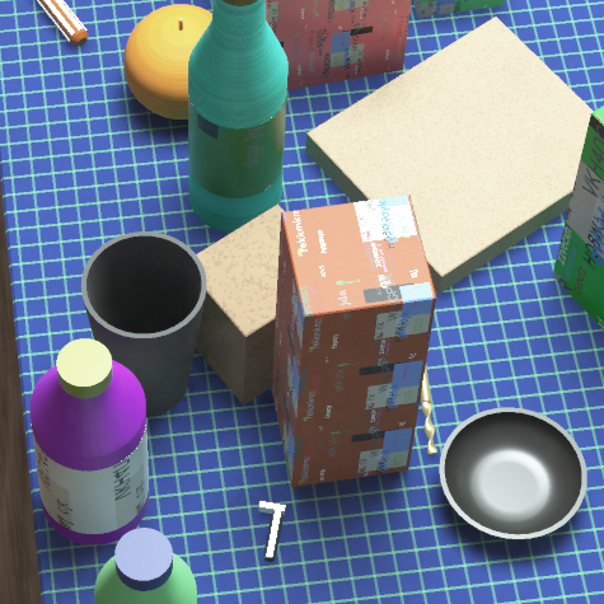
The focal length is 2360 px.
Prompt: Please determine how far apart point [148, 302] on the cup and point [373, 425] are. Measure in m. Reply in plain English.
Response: Around 0.16 metres.

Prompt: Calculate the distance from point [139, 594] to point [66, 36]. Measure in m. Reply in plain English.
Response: approx 0.49 metres

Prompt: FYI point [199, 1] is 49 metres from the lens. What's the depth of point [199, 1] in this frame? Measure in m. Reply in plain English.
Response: About 1.61 metres, going by the photo. Is 49 metres a typo?

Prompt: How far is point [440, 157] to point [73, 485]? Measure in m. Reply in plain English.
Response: The distance is about 0.35 metres.

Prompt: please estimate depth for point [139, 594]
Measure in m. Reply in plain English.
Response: About 1.23 metres from the camera.

